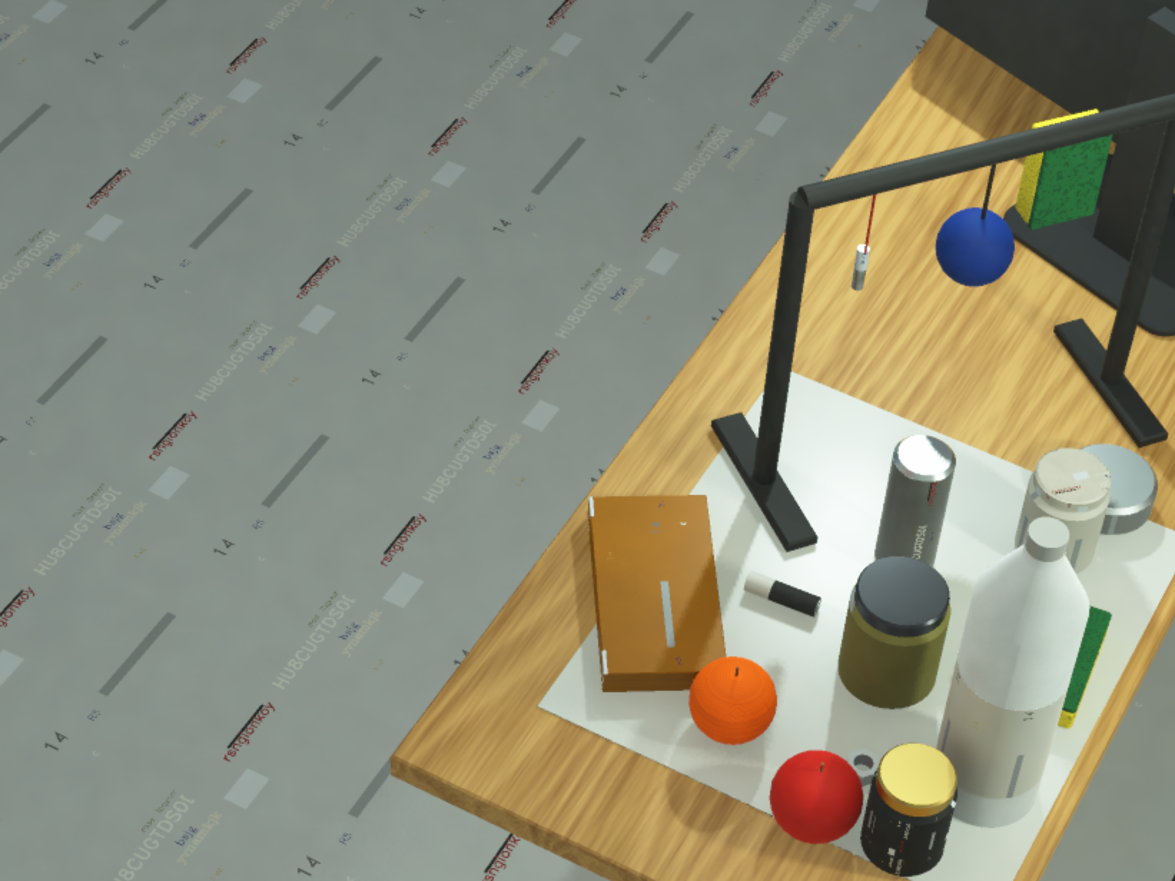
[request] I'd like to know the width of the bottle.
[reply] approx. 0.09 metres
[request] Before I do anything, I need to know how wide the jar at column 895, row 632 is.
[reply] approx. 0.08 metres
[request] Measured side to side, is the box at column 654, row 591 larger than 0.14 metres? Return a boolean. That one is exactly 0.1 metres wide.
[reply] false
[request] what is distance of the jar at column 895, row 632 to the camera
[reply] approx. 2.06 metres
